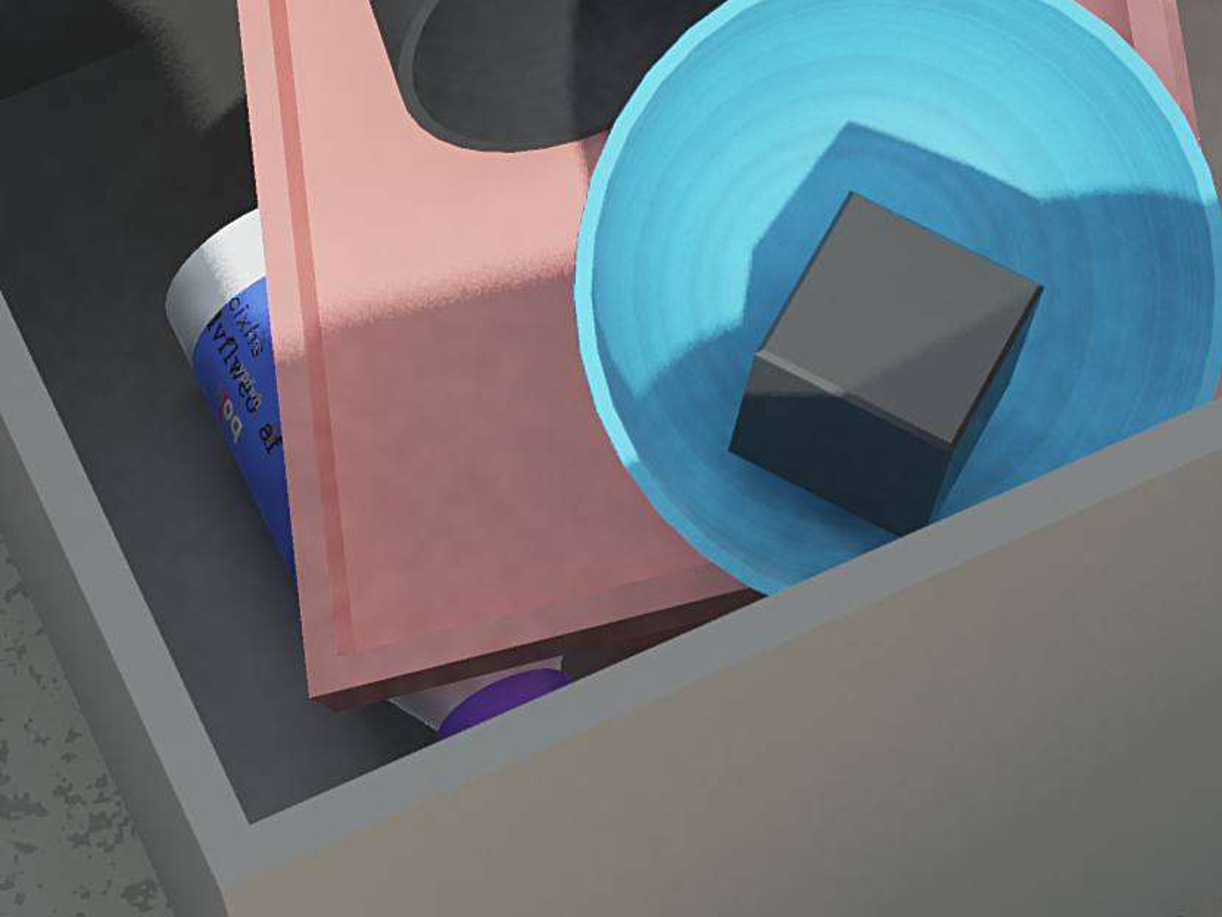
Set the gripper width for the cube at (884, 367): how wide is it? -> 0.045 meters
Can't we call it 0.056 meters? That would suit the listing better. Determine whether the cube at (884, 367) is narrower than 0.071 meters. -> Yes
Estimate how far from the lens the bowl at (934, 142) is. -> 1.072 meters
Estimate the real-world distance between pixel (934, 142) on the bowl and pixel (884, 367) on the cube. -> 0.073 meters
